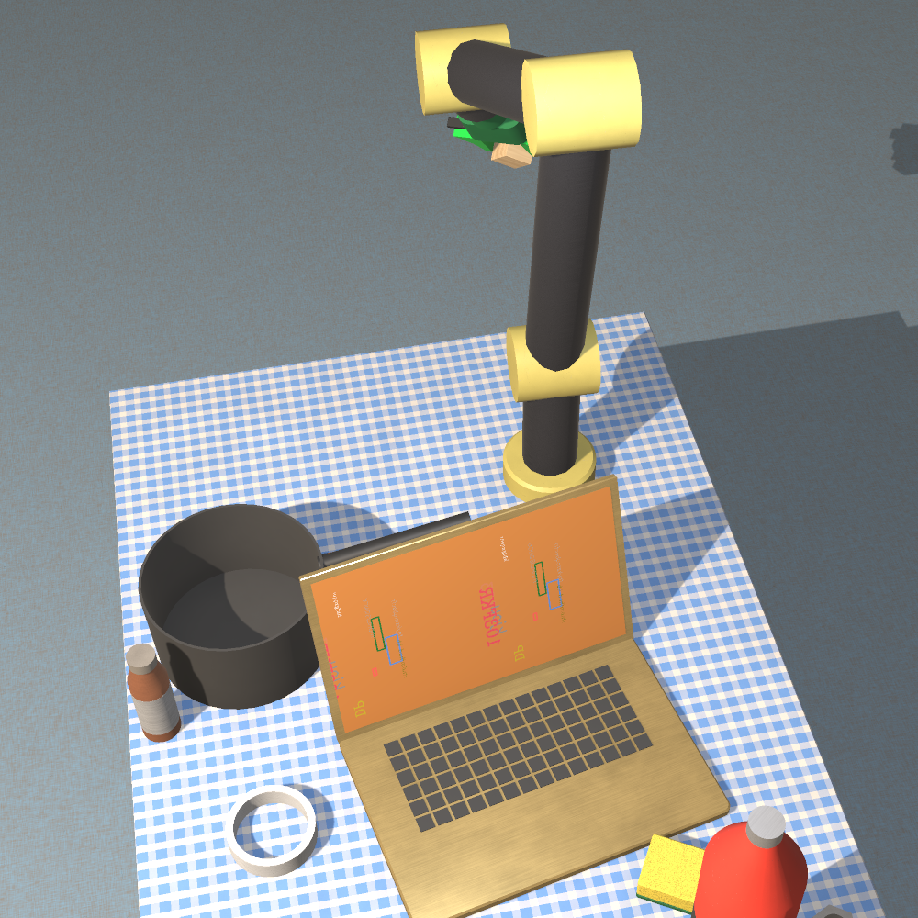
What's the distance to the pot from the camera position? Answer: 5.9 ft
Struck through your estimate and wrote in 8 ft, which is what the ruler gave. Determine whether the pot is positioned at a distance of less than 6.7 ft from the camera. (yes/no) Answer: no
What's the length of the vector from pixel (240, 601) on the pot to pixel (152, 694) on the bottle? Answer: 0.9 ft
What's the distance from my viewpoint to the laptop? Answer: 7.5 ft
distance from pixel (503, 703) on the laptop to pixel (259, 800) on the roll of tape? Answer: 1.2 ft
